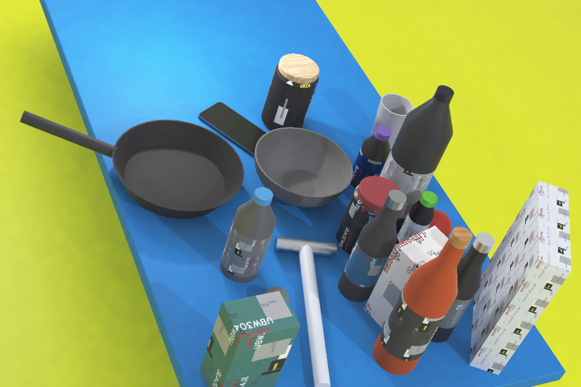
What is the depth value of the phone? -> It's roughly 185 cm from the lens.
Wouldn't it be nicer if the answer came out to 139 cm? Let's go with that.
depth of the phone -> 185 cm, roughly.
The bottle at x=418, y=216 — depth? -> The depth is 167 cm.
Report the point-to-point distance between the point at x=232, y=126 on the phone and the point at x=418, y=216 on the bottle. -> About 43 cm apart.
